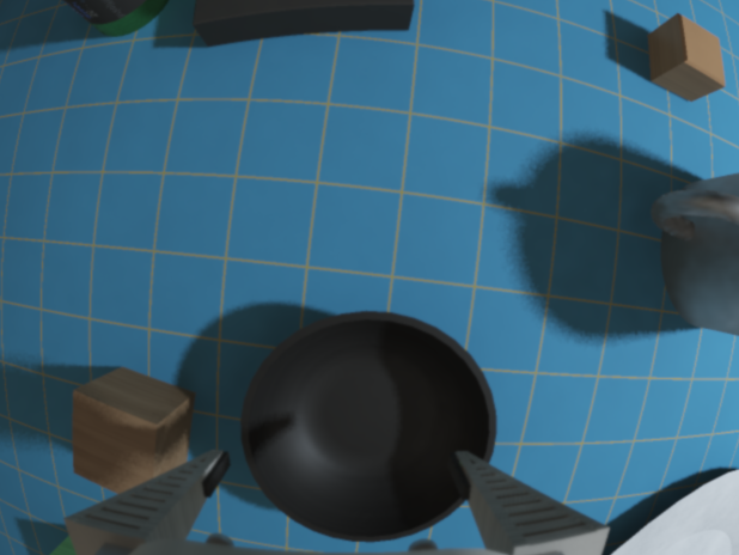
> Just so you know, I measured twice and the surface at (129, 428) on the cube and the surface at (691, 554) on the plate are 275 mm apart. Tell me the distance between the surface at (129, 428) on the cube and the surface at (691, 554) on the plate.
275 mm, as you mentioned.
